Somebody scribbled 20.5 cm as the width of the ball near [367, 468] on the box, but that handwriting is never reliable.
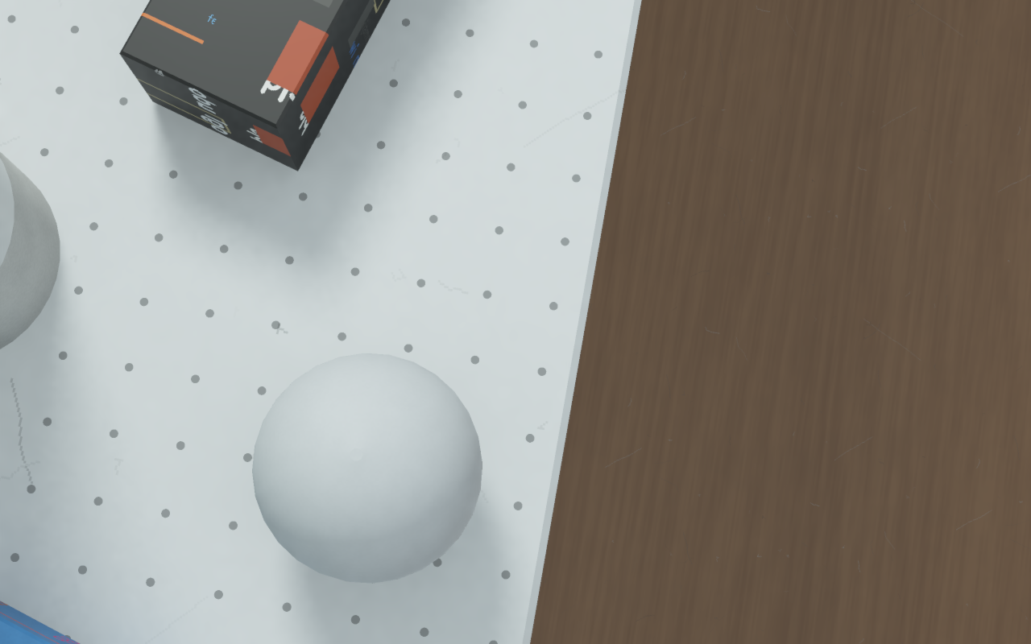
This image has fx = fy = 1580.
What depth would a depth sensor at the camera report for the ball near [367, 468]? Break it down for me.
Real size ≈ 5.5 cm
Opposite edges: (259, 434), (476, 501)
Apparent size = √((476 - 259)² + (501 - 434)²) = 227 px
Distance from the camera = focal length × real size / apparent size = 1580 × 5.5 / 227 = 38.3 cm
